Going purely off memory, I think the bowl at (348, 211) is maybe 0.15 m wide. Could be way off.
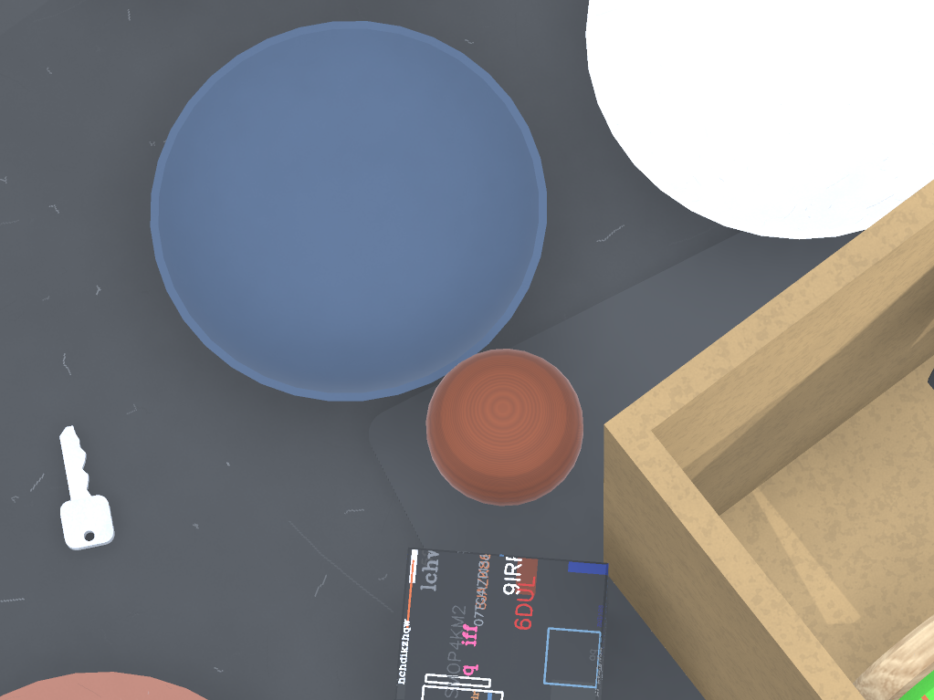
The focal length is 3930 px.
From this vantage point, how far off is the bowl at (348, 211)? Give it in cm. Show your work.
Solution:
Real size ≈ 14.5 cm
Edges: (151, 210), (546, 210)
Apparent size = 546 - 151 = 395 px
Depth = focal length * real size / apparent size = 3930 * 14.5 / 395 = 144.3 cm
